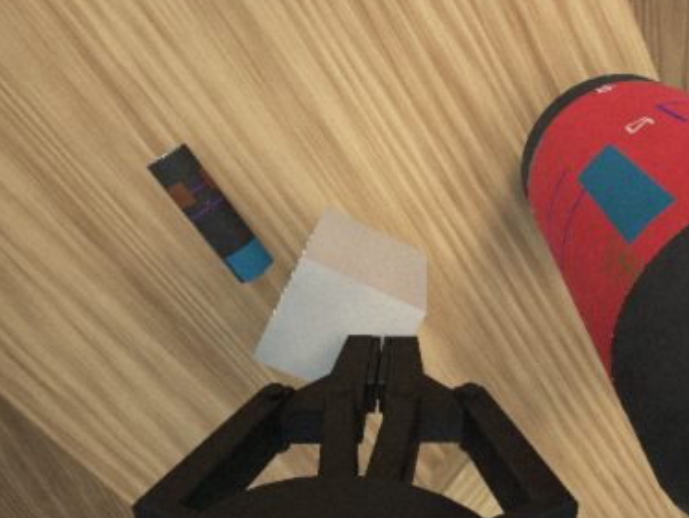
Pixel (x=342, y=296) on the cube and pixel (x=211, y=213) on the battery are 0.056 m apart.
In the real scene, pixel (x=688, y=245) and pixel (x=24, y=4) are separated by 0.199 m, point to point.
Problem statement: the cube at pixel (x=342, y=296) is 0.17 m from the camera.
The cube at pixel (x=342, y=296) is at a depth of 0.17 m.
